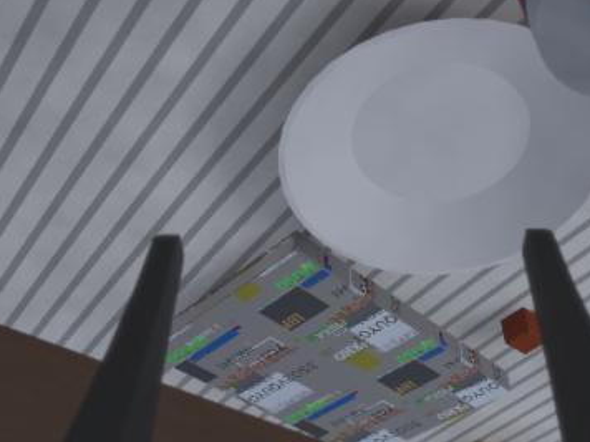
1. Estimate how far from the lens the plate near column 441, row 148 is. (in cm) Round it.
33 centimeters.
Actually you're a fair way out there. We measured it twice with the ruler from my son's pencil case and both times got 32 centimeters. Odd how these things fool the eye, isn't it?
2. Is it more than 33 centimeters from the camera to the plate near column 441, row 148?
No.
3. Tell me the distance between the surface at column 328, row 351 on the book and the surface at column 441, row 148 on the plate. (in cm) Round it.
15 centimeters.
